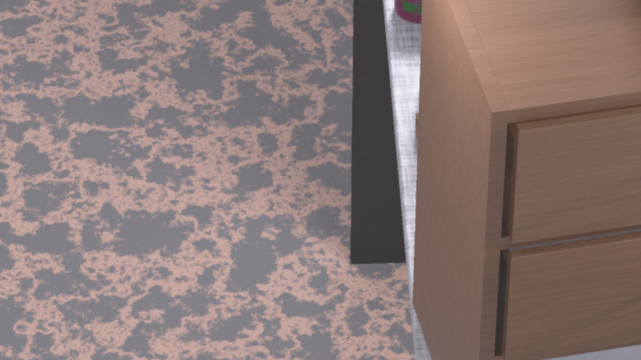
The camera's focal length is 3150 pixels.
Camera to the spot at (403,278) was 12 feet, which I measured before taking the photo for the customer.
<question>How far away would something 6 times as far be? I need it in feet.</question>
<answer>72 feet</answer>
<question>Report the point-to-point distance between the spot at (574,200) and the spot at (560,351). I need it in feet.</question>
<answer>About 0.5 feet</answer>
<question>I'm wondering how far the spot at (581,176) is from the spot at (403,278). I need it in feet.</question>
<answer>About 4.5 feet</answer>
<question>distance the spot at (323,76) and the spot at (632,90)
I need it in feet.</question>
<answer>About 5.5 feet</answer>
